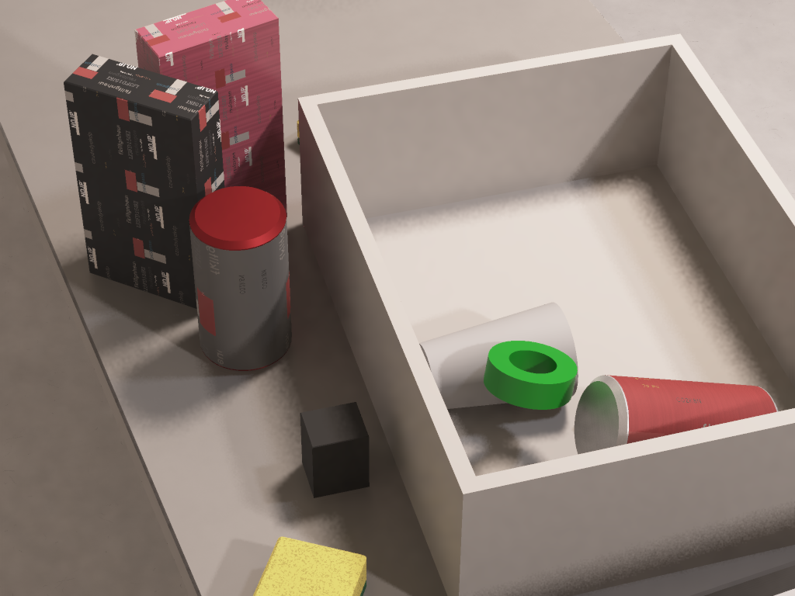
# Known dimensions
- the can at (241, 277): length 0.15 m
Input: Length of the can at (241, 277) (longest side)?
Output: 0.15 m
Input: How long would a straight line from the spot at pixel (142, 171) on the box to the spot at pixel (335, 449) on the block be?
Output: 0.28 m
